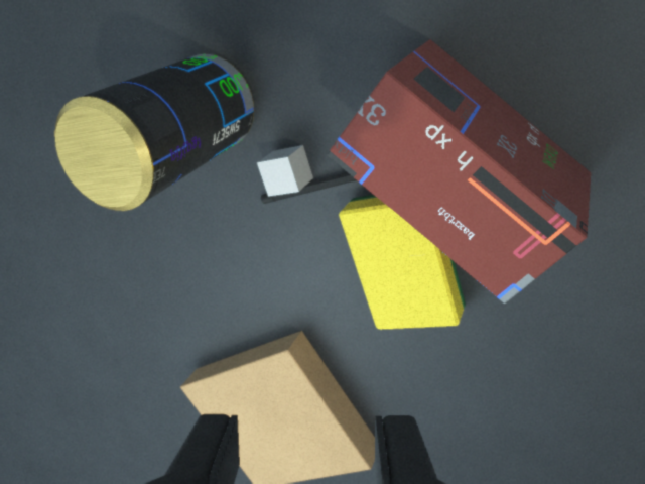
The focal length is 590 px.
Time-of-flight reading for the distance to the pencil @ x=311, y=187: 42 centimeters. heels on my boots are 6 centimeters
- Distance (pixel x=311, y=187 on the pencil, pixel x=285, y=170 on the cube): 3 centimeters
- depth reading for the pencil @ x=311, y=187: 42 centimeters
